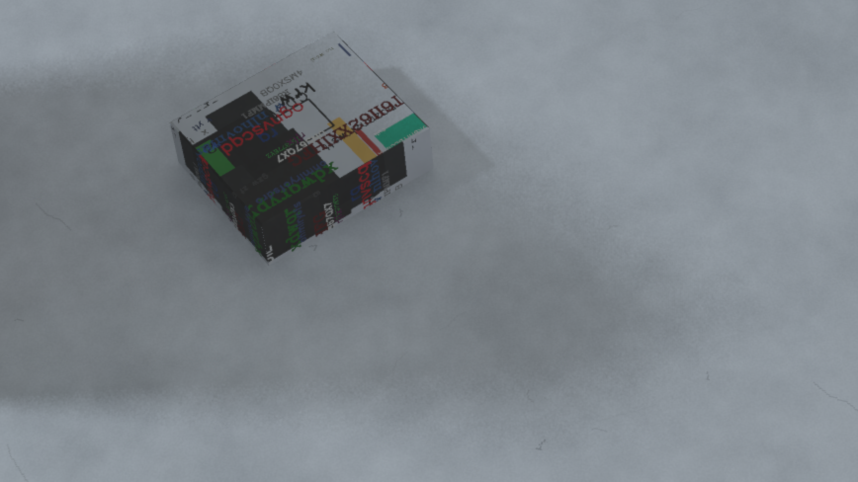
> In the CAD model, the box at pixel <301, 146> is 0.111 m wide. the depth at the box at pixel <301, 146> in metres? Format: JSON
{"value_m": 1.166}
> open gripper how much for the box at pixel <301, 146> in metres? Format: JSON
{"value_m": 0.111}
